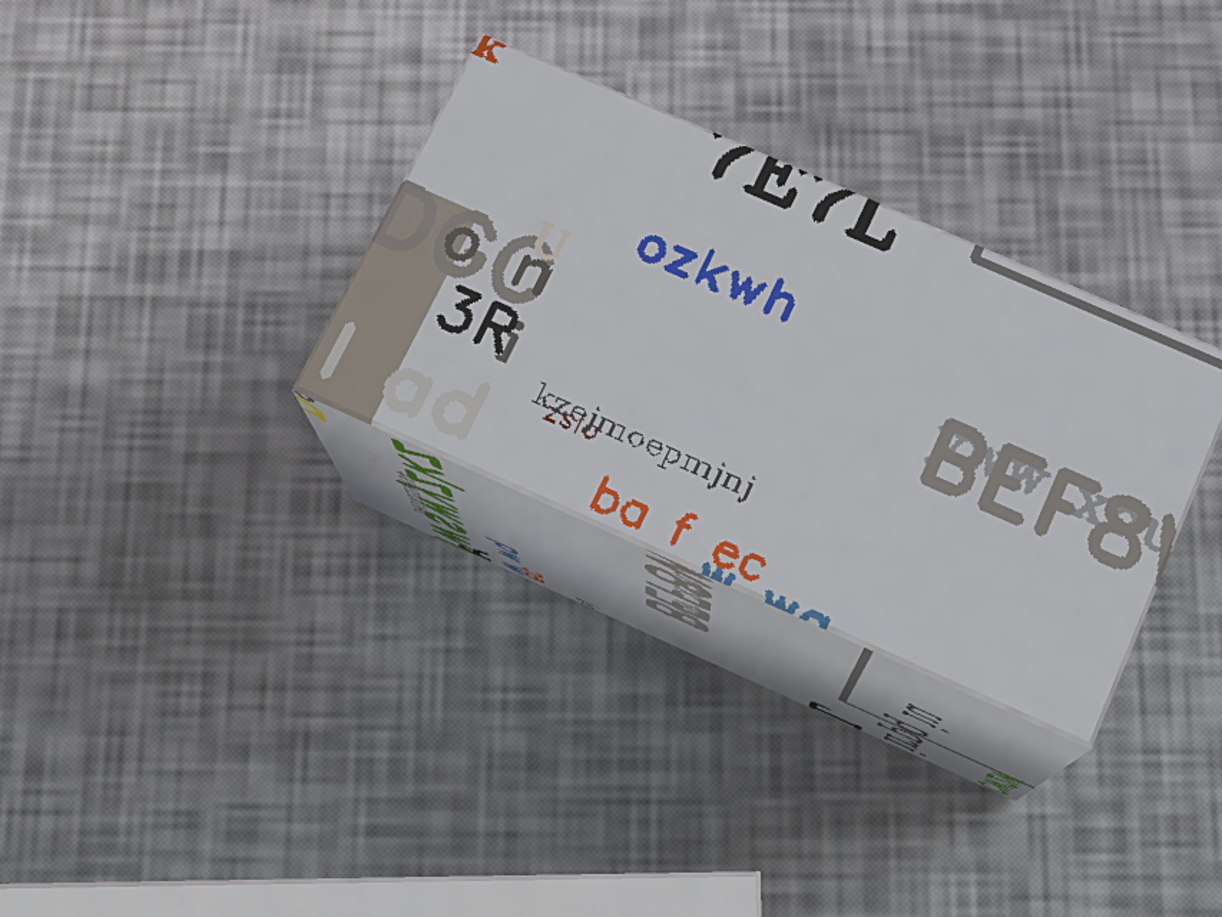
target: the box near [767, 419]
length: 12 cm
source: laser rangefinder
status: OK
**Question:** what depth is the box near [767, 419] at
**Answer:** 29.9 cm from the camera.

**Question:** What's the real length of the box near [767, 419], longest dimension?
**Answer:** It's 12 cm.

